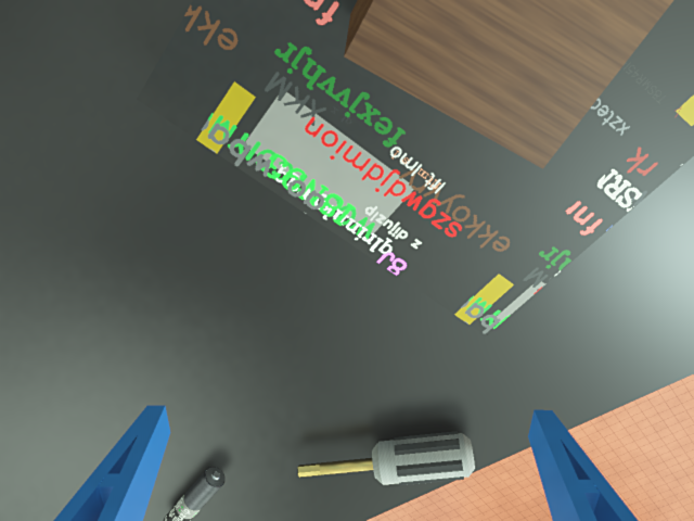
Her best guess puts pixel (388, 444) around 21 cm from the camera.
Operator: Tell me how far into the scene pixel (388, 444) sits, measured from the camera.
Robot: about 25.4 cm
